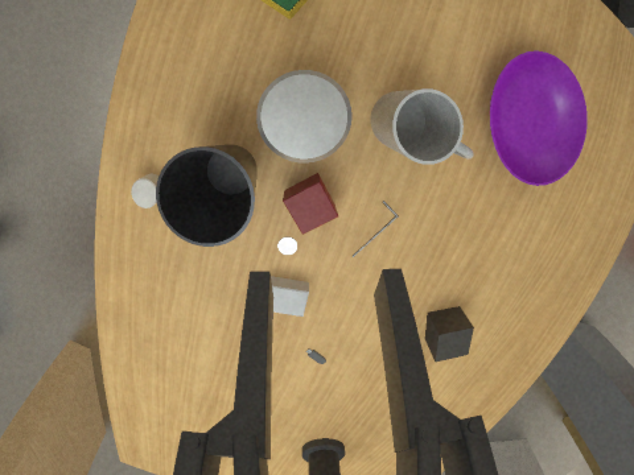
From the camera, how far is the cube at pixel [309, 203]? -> 13.2 inches
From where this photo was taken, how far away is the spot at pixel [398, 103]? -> 10 inches
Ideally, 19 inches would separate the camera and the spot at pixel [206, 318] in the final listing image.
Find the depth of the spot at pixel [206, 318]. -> 17.3 inches
